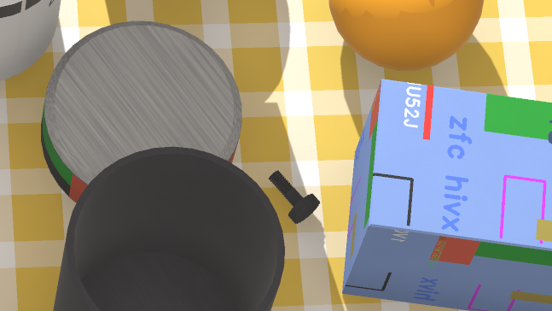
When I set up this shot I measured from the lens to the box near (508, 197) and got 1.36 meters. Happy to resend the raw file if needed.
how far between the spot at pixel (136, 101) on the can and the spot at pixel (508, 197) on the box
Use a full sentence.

The Euclidean distance from the spot at pixel (136, 101) on the can to the spot at pixel (508, 197) on the box measures 0.17 meters.

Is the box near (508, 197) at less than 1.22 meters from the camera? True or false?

false

